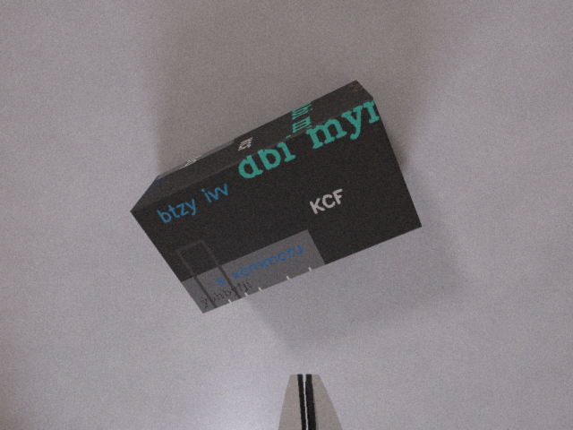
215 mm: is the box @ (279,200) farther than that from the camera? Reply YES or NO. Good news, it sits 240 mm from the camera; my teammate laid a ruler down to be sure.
YES.
